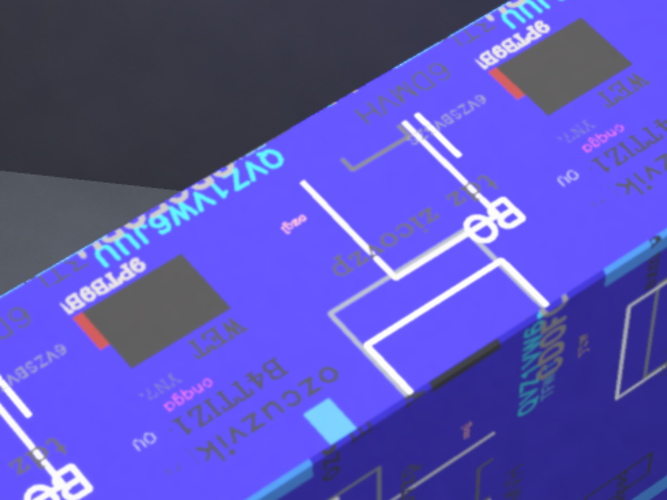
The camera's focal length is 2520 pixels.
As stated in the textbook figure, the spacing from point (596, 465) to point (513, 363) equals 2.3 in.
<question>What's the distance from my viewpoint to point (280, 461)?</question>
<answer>15.6 in.</answer>
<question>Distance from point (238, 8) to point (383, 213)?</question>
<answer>7.7 in.</answer>
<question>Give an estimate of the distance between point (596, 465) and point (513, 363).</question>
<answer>2.3 in.</answer>
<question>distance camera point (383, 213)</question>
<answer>16.7 in.</answer>
